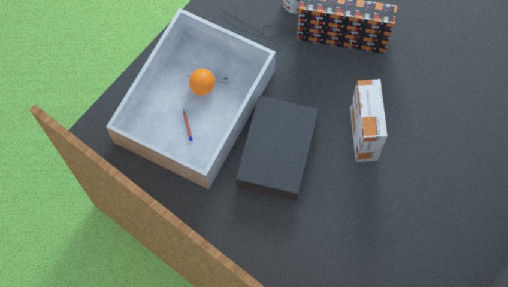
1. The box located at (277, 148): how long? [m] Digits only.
0.26
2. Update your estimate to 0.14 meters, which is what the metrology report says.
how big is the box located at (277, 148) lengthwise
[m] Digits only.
0.14
